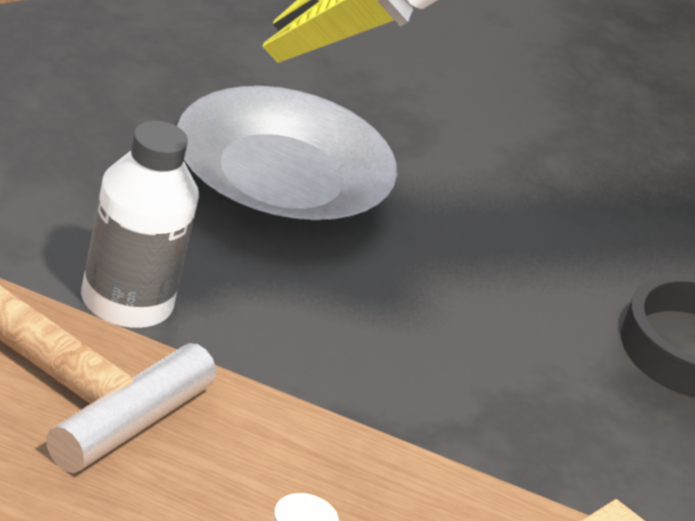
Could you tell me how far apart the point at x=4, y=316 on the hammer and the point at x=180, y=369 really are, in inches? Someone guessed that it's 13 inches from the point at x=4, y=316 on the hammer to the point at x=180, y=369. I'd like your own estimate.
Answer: ~4 inches.
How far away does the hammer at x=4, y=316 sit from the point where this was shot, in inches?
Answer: ~53.6 inches.
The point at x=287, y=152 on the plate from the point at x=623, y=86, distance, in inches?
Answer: ~11.4 inches.
